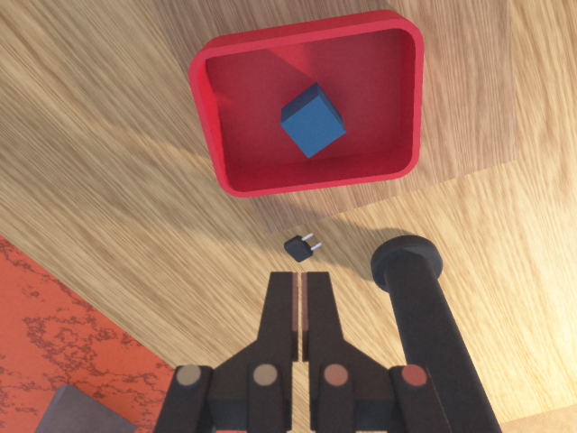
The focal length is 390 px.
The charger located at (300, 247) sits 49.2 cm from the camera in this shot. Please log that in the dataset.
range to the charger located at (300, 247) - 49.2 cm
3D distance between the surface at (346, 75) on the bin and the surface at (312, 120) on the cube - 6.3 cm
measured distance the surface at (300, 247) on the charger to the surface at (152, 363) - 147.8 cm
